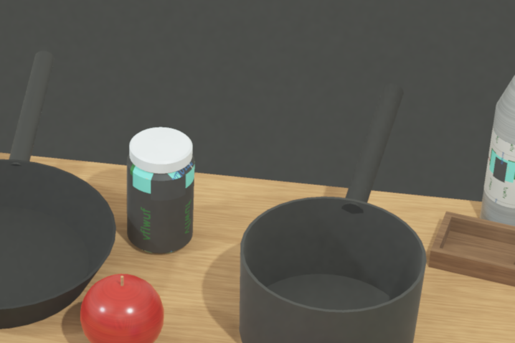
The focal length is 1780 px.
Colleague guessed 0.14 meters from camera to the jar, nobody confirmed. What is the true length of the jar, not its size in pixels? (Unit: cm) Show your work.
Distance ≈ 176.2 cm
Endpoints: (160, 127), (160, 253)
Size in pixels = 253 - 127 = 126 px
Physical size = distance × size in pixels / focal length = 176.2 × 126 / 1780 = 12.5 cm
